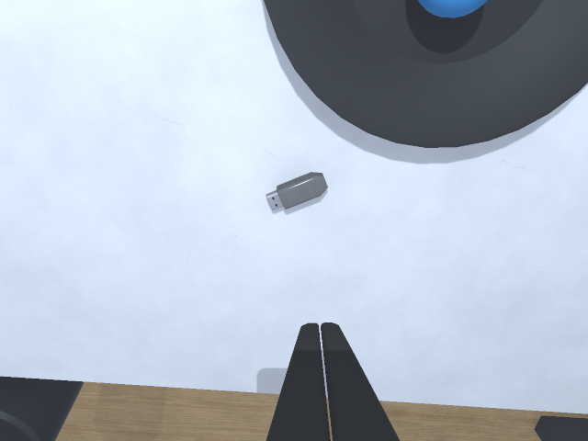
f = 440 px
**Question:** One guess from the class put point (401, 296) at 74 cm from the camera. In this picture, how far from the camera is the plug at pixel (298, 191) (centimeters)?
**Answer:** Depth: 25.9 cm.

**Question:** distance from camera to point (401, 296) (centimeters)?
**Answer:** About 30.9 cm from the camera.

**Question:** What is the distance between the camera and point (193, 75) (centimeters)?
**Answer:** Its depth is about 23.9 cm.

